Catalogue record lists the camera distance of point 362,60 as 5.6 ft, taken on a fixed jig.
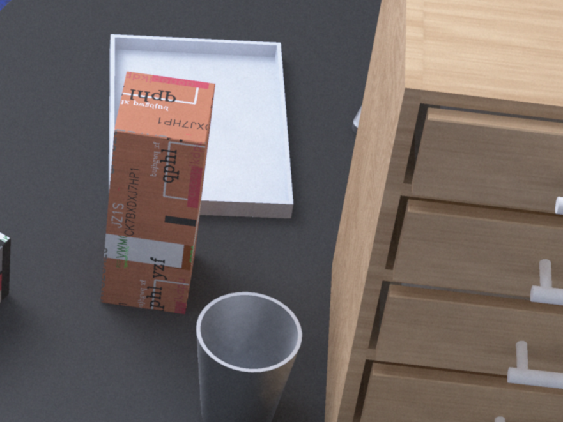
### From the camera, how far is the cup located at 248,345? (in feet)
4.7

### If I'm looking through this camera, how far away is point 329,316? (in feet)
5

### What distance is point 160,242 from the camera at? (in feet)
4.8

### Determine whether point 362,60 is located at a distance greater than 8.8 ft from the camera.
no

